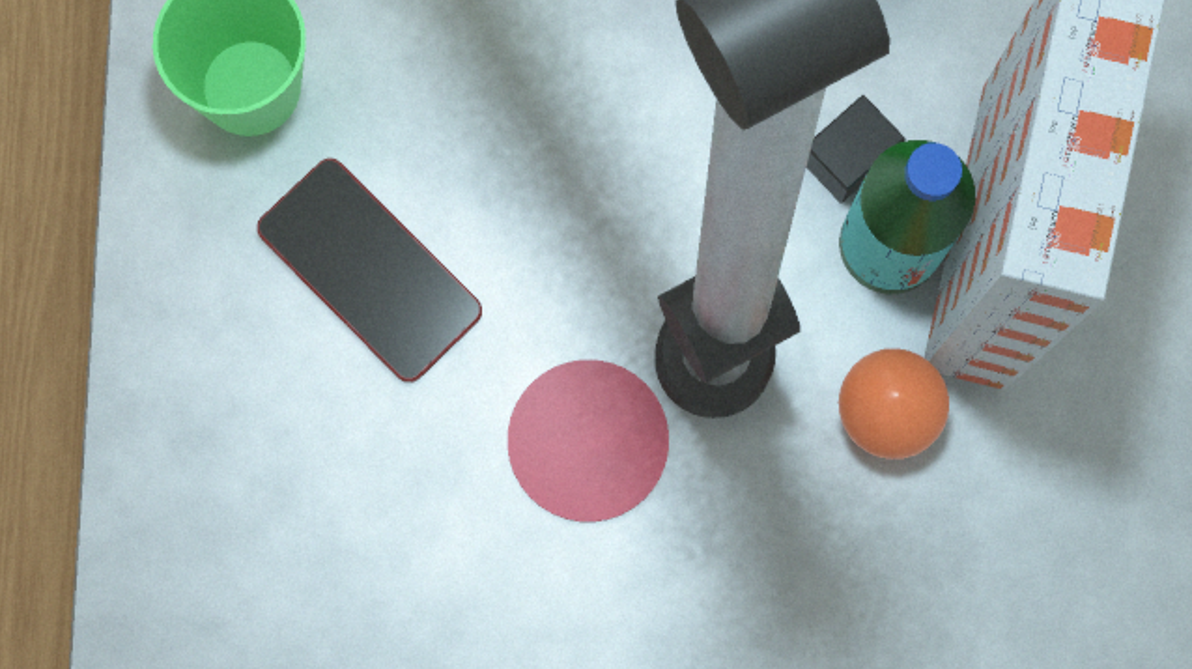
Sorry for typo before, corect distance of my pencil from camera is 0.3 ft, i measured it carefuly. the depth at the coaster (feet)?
Approx. 5.1 ft
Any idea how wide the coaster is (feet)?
Approx. 0.3 ft
